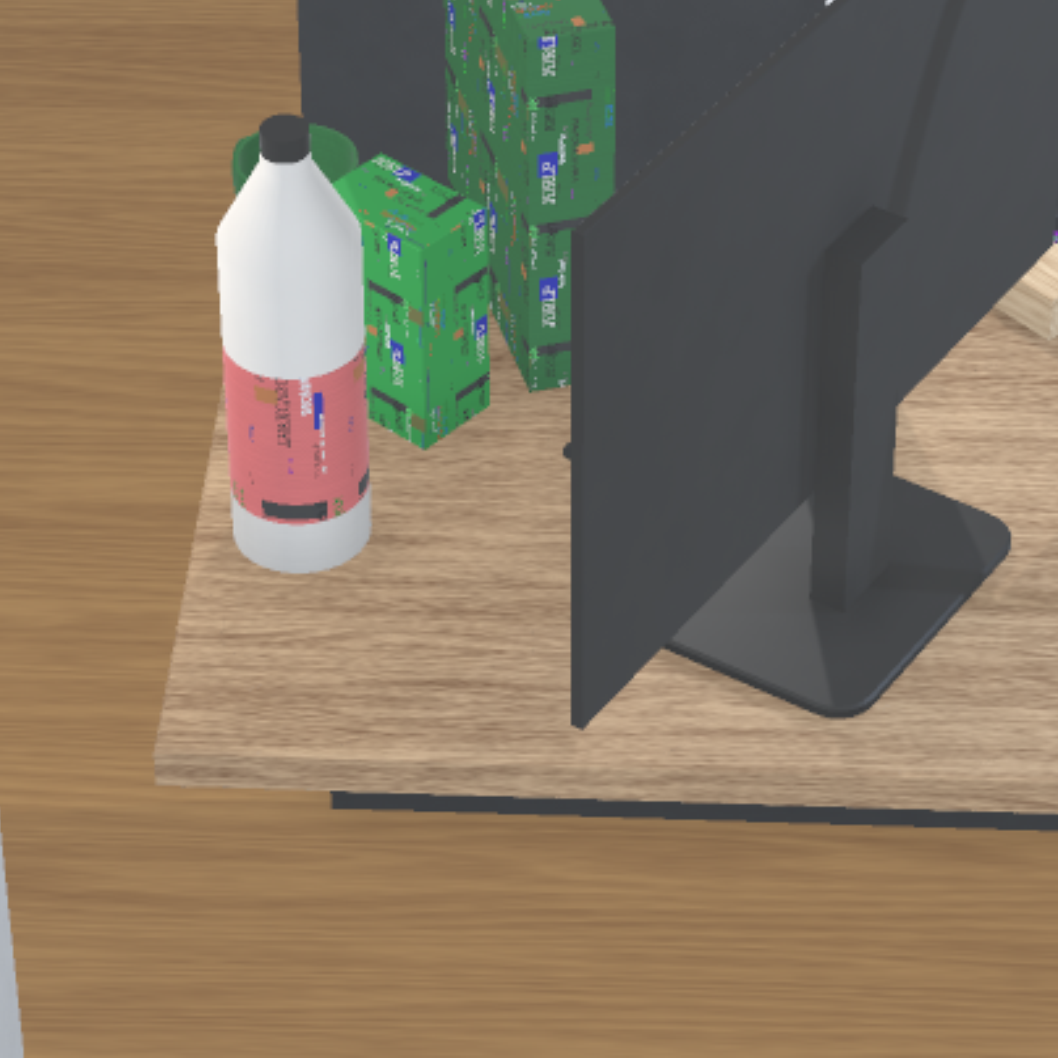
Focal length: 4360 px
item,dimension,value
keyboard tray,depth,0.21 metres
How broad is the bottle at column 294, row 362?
It measures about 0.09 metres.
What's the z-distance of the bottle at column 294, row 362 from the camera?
Depth: 2.66 metres.
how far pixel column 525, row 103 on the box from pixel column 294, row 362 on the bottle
About 0.24 metres, straight-line.
